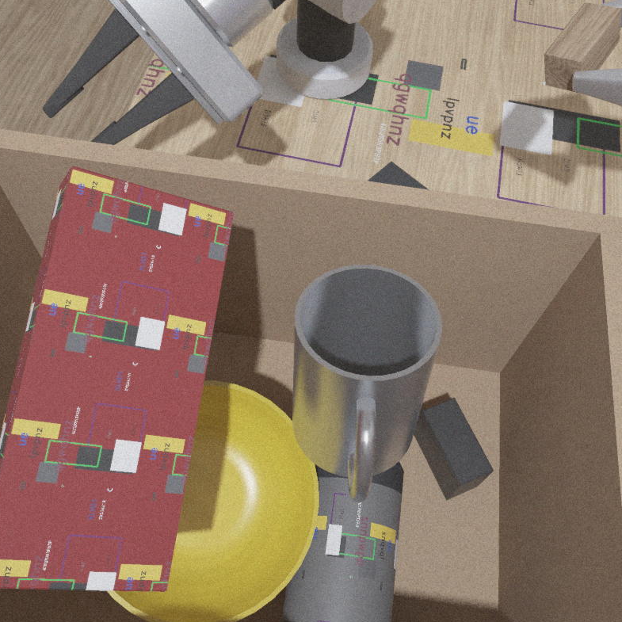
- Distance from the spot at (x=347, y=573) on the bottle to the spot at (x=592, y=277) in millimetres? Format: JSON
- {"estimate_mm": 229}
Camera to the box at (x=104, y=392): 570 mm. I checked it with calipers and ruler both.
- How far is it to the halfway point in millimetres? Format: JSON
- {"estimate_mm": 285}
